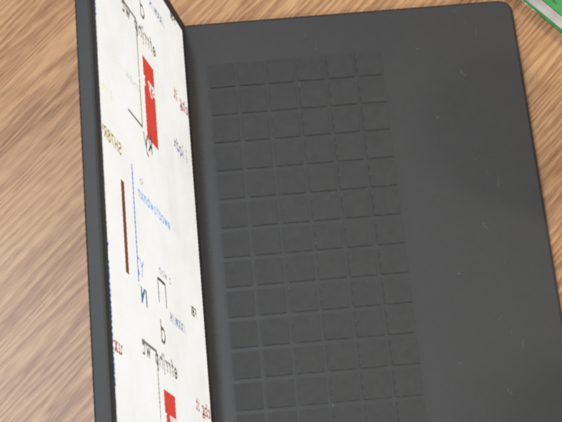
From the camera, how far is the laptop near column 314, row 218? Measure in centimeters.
About 88.6 cm.
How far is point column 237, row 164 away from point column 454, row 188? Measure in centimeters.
About 13.6 cm.
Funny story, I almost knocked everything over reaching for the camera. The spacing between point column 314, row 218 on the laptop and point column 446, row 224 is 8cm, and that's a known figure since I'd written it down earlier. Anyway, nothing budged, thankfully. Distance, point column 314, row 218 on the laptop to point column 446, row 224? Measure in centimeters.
8 cm.
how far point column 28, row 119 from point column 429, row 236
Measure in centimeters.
About 26.1 cm.
